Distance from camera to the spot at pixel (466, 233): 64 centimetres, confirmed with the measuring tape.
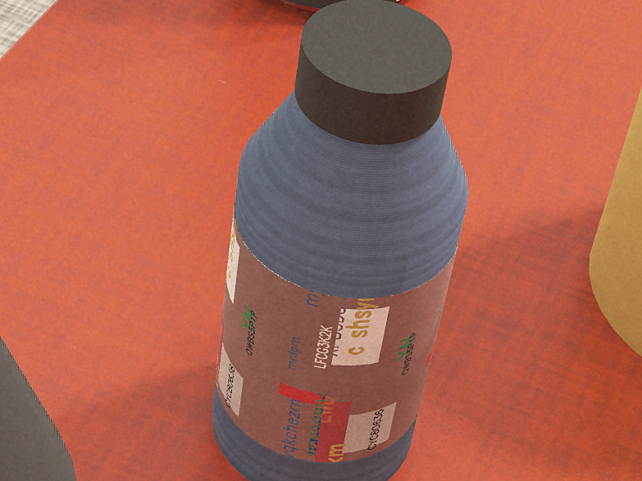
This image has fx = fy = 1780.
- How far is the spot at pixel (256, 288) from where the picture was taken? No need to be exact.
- around 50 centimetres
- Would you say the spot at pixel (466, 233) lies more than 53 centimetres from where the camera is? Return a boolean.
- true
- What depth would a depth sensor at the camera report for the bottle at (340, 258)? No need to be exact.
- around 47 centimetres
